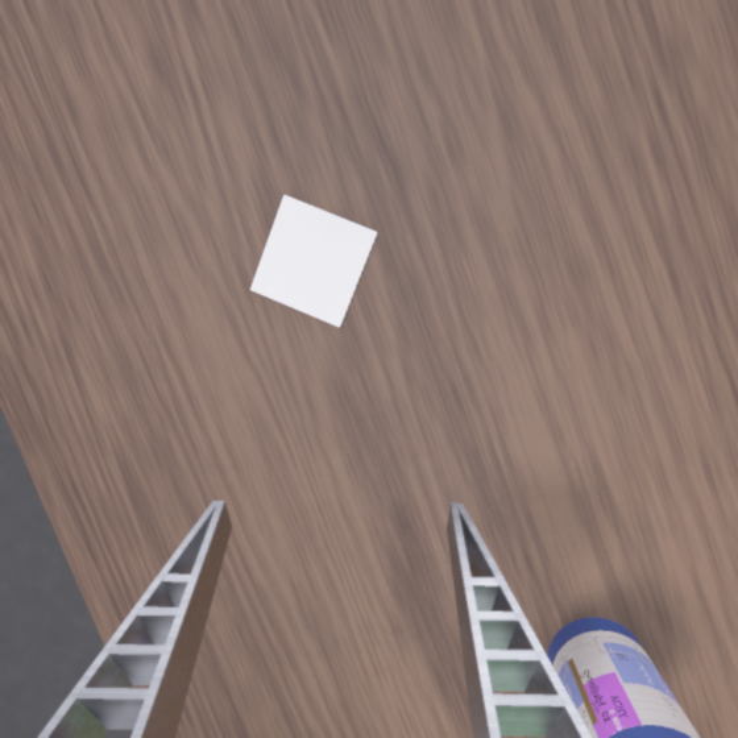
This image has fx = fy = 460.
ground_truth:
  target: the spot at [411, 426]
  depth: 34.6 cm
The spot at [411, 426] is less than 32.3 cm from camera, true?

no

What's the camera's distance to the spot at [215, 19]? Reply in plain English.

32.8 cm from the camera.

